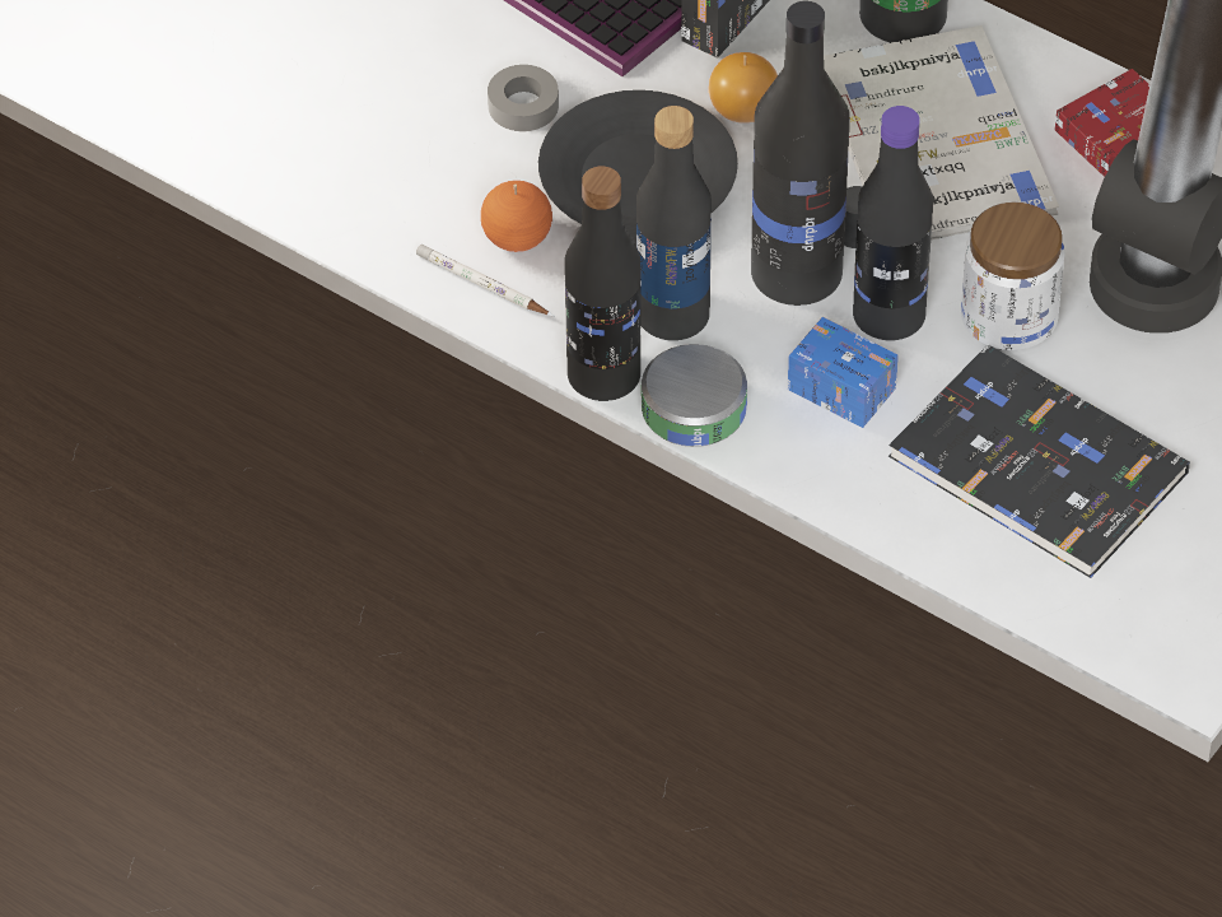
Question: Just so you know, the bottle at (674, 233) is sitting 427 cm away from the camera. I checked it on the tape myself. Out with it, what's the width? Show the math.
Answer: Depth = 427.0 cm (as stated)
Endpoints: (637, 223), (710, 223)
Apparent size = 710 - 637 = 73 px
Focal length ≈ 4690 px
Actual size = depth × apparent size / focal length = 427.0 × 73 / 4690 = 6.6 cm
